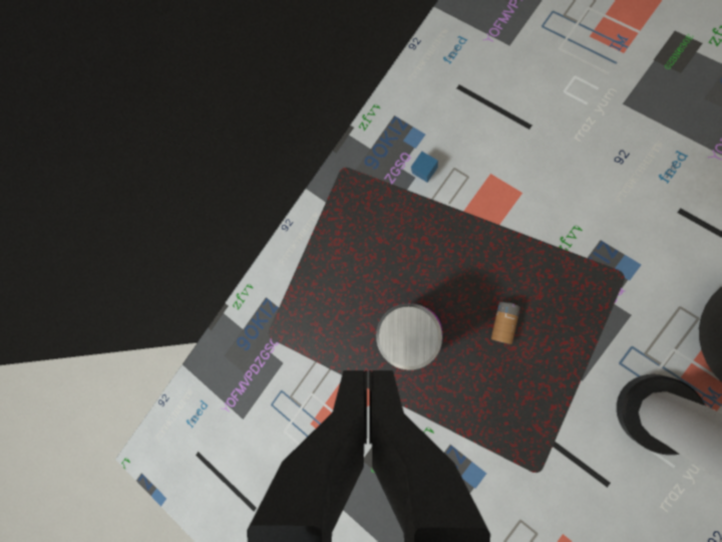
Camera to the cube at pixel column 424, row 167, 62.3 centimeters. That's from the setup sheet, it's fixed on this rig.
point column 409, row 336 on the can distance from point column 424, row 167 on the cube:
27 centimeters
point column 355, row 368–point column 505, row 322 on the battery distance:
23.9 centimeters
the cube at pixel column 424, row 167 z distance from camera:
62.3 centimeters
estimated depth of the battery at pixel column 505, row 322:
57.6 centimeters
